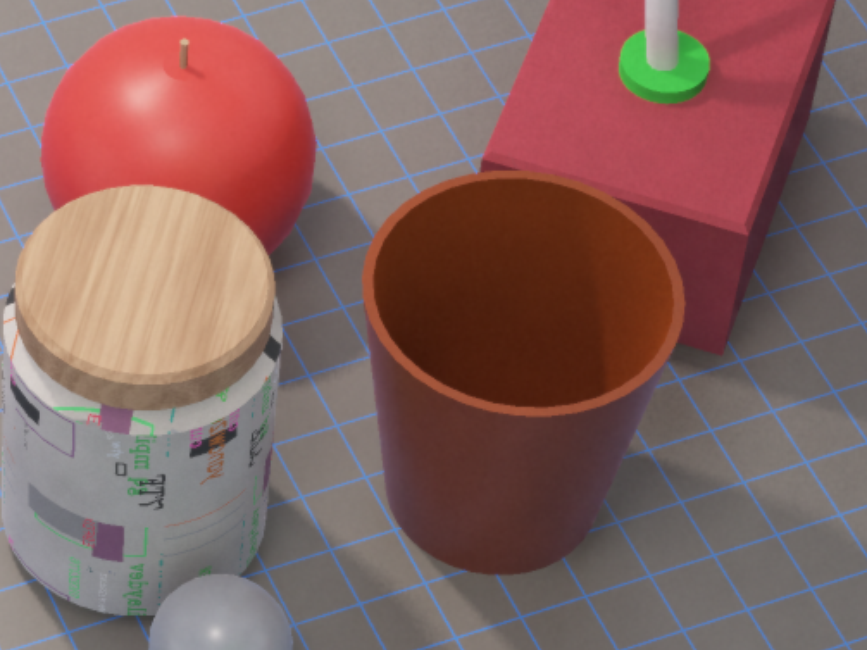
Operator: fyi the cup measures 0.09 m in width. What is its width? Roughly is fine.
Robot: 0.09 m.
